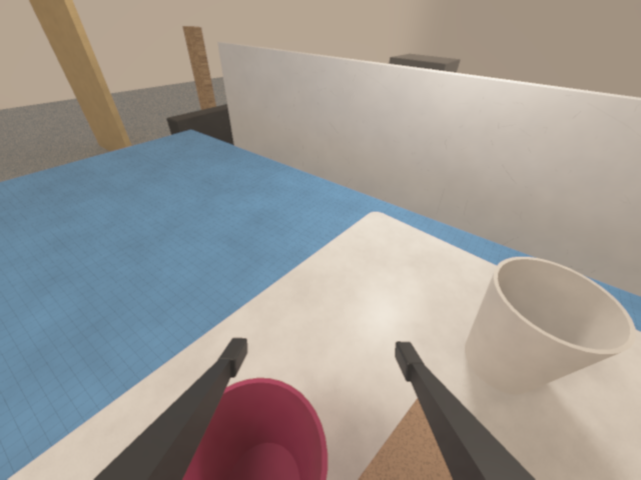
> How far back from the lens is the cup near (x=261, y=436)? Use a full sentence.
Measured from the camera, the cup near (x=261, y=436) is 20.5 cm away.
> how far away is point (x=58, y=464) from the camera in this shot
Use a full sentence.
The distance from the camera to point (x=58, y=464) is 19.9 cm.
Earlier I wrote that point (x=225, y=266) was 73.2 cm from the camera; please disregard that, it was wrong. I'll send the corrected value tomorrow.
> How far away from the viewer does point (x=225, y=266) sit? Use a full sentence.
Point (x=225, y=266) sits 35.9 cm from the camera.
